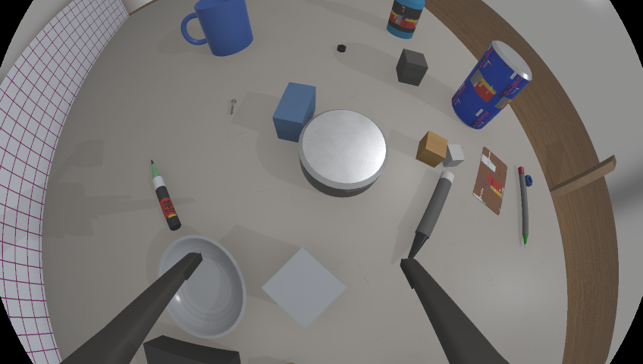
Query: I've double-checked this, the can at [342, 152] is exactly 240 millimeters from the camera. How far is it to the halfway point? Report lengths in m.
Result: 0.12 m.
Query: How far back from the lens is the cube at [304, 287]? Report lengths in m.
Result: About 0.18 m.
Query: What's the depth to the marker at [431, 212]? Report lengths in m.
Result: About 0.246 m.
